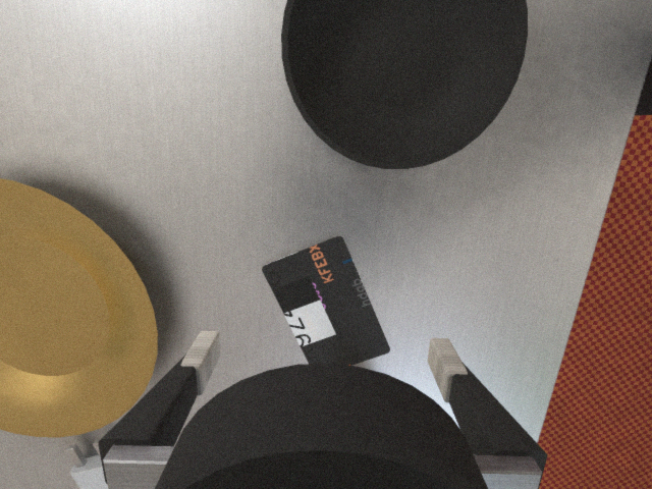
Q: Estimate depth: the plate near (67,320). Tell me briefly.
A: 24.2cm or so.
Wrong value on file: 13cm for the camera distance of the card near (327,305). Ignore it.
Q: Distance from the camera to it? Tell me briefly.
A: Roughly 23.5cm.
